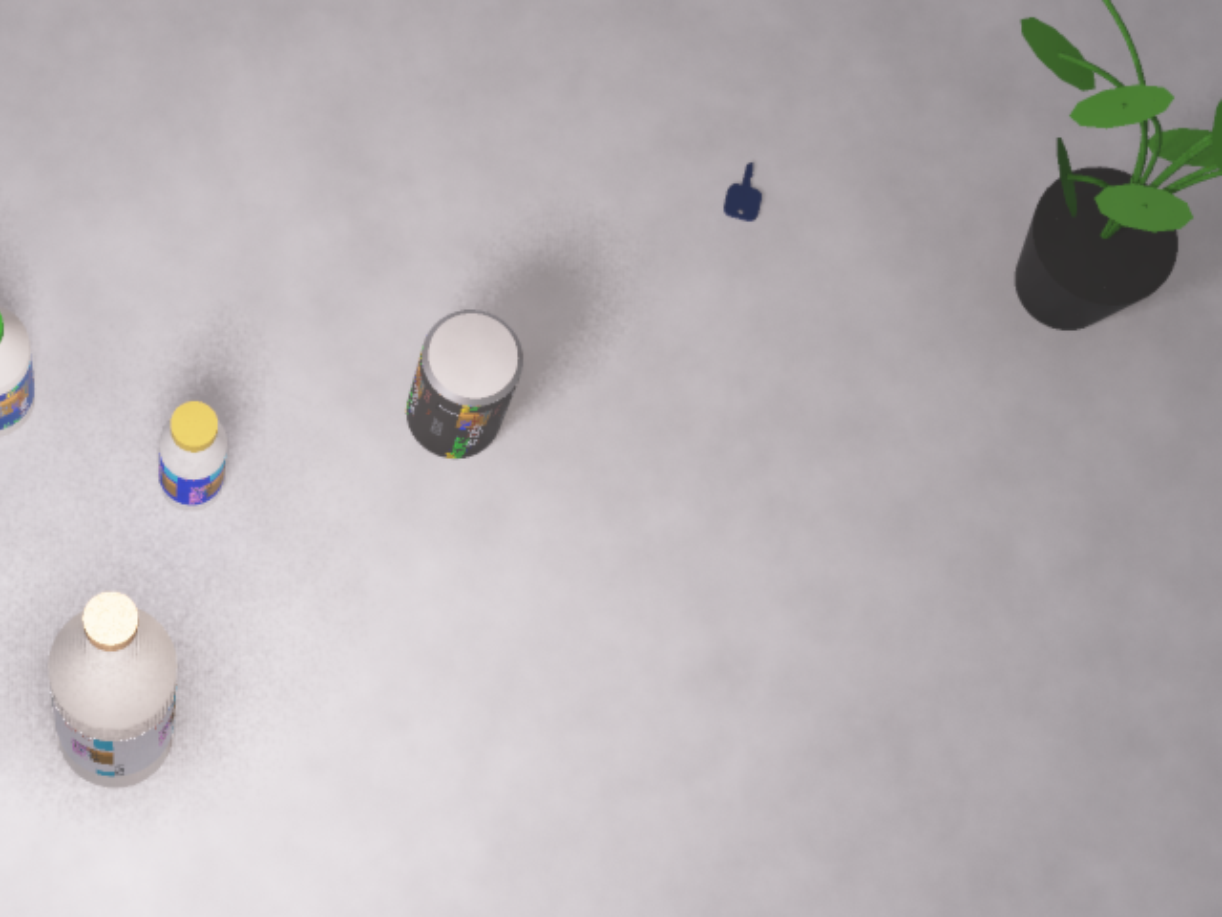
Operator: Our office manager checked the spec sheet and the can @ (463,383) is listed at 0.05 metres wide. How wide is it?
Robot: 0.05 metres
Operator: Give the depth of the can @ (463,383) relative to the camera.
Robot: 1.41 metres
